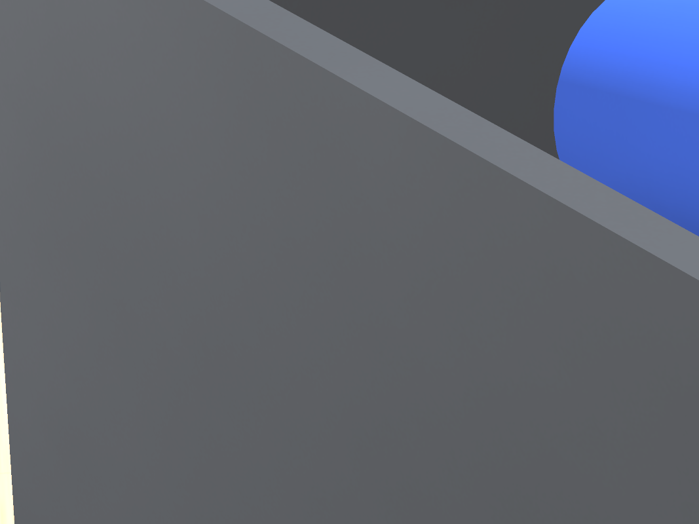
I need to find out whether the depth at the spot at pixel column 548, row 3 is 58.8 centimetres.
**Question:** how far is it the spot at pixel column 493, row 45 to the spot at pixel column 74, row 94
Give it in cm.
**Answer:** ~13.1 centimetres.

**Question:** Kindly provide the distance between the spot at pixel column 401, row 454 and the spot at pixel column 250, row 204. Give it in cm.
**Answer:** ~4.8 centimetres.

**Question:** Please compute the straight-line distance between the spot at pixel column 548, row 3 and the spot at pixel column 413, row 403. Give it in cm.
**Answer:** ~18.2 centimetres.

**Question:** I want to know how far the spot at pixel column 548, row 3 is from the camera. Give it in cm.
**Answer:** ~53.8 centimetres.

